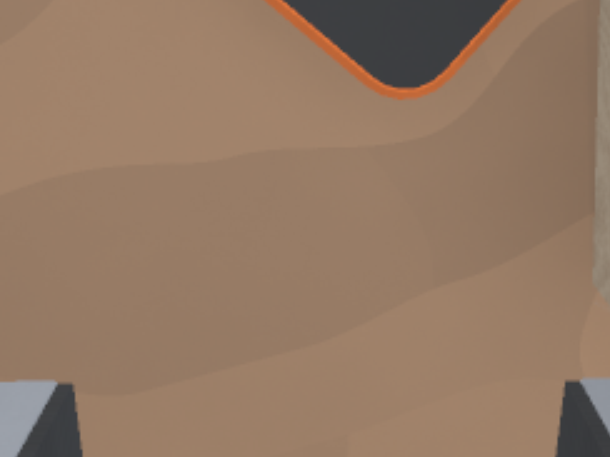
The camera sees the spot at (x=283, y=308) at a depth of 14.7 cm.
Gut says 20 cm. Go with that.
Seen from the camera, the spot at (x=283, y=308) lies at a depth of 14.7 cm.
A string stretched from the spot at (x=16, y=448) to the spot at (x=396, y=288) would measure 7.5 cm.
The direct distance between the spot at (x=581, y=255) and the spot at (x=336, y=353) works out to 5 cm.
